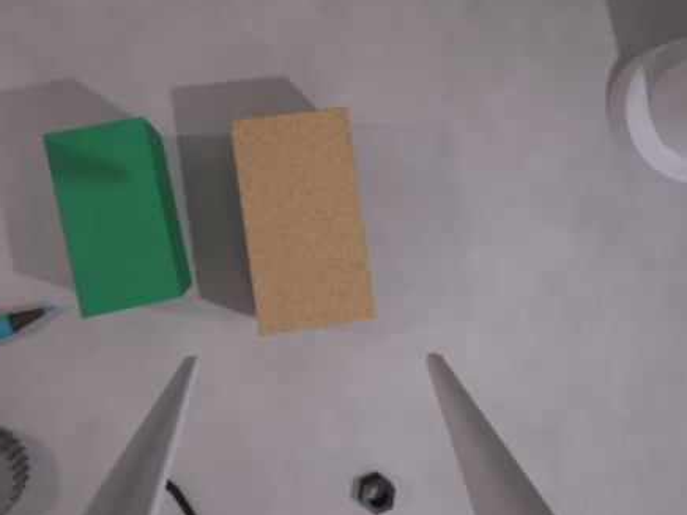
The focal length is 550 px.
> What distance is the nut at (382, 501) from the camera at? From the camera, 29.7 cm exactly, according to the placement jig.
It's 29.7 cm away.
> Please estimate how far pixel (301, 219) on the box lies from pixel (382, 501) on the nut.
It comes to 15.9 cm.
